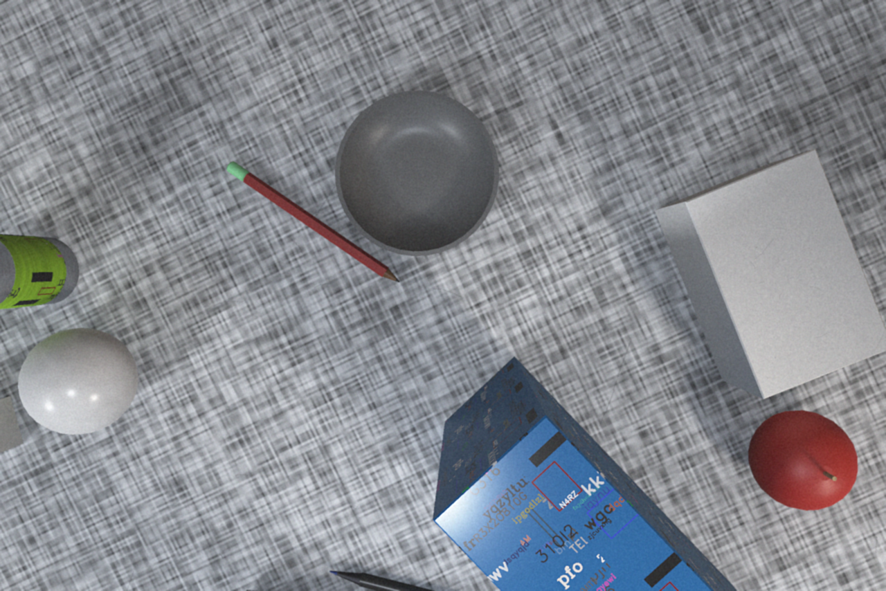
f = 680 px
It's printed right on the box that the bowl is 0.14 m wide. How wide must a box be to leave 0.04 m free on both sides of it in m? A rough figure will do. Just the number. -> 0.22
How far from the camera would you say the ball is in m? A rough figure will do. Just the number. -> 0.54
